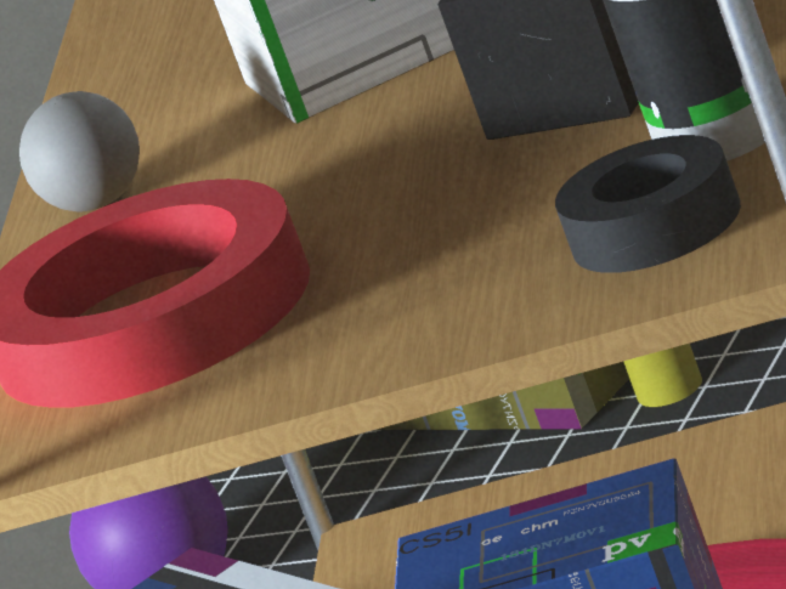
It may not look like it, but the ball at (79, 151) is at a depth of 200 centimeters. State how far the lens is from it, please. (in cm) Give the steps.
Distance from the camera = 200.0 cm (your figure)
There's nothing to calculate: the depth is 200.0 cm.
